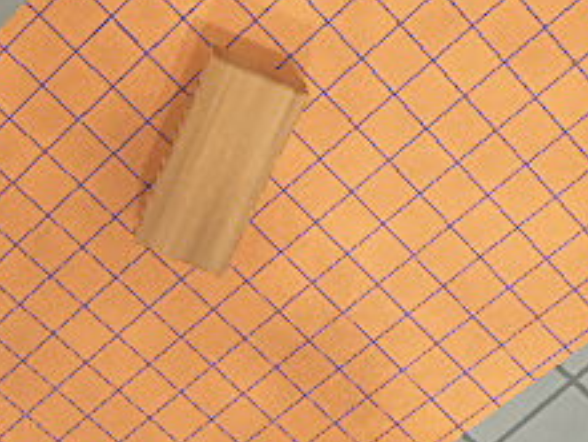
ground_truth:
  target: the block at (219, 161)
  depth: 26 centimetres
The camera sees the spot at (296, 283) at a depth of 29.6 centimetres.
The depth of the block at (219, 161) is 26 centimetres.
